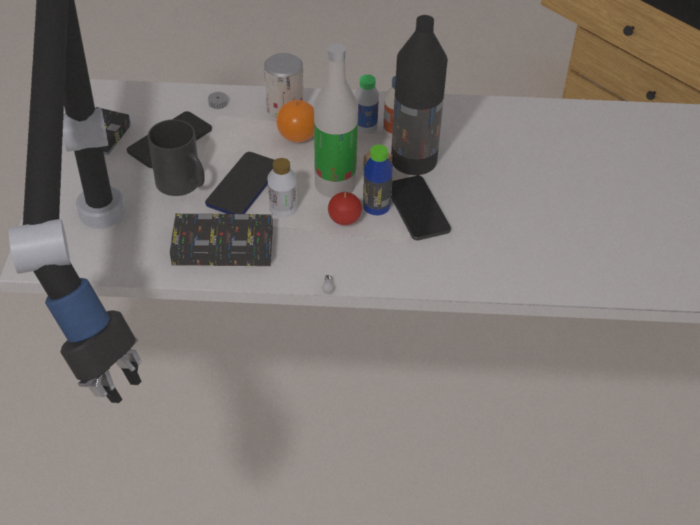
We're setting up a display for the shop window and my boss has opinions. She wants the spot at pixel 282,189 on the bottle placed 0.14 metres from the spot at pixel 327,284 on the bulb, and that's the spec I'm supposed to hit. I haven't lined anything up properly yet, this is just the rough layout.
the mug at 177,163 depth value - 1.87 metres
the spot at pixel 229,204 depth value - 1.9 metres
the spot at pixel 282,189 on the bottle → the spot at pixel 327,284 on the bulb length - 0.2 metres
